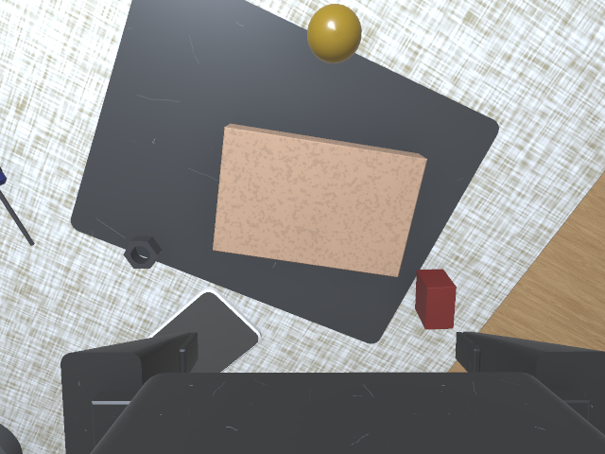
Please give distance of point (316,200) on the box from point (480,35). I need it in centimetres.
roughly 18 cm
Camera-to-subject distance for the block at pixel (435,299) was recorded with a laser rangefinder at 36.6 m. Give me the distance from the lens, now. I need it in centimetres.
I think there's been a mix-up: it looks like 36.6 cm, not 36.6 m.
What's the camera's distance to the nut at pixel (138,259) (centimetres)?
roughly 38.7 cm
